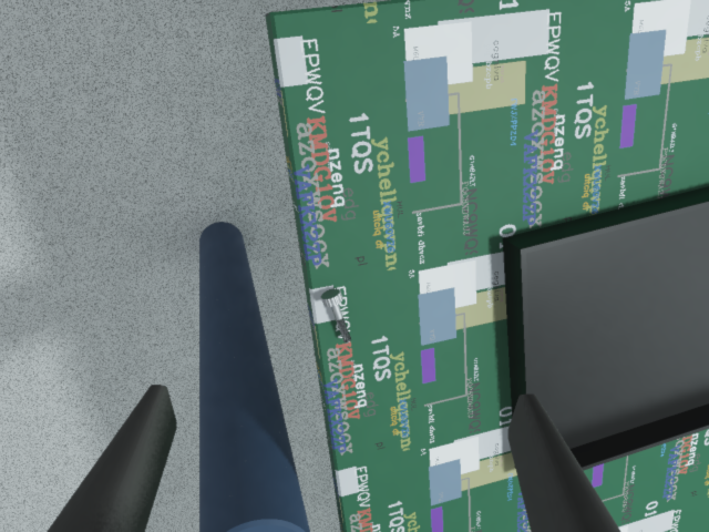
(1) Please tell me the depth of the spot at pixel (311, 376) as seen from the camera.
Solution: 1.342 metres, roughly.
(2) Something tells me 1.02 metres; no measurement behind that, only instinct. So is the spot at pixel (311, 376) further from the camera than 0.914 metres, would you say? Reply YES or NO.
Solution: YES.
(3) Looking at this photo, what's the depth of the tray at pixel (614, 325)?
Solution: Maybe 0.47 metres.
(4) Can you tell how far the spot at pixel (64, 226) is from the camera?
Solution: Its depth is about 1.085 metres.
